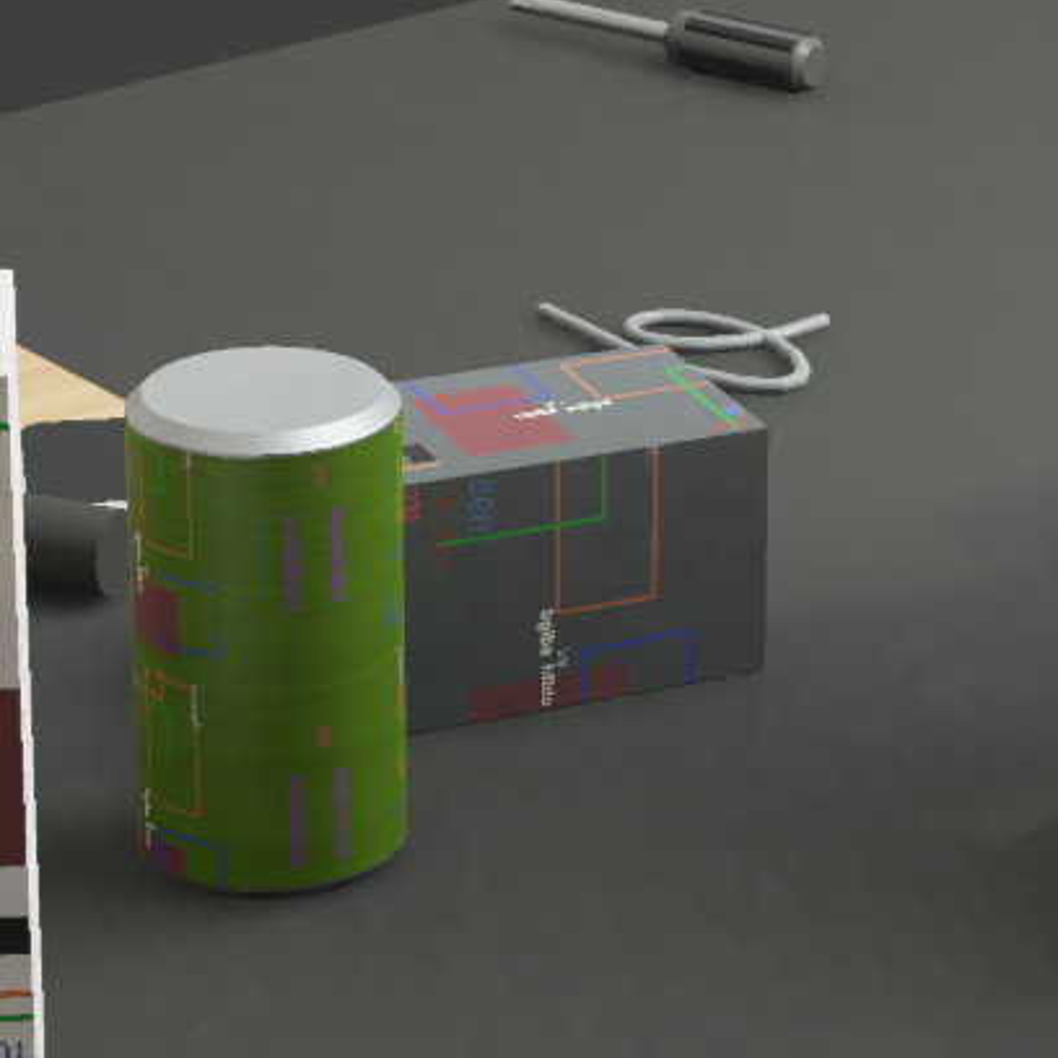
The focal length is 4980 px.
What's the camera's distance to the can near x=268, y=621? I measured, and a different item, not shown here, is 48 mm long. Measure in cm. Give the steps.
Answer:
Physical span ≈ 13.3 cm
Endpoints: (261, 348), (272, 897)
Apparent span = √((272 − 261)² + (897 − 348)²) = 549 px
Distance from the camera = focal length × physical span / apparent span = 4980 × 13.3 / 549 = 120.6 cm
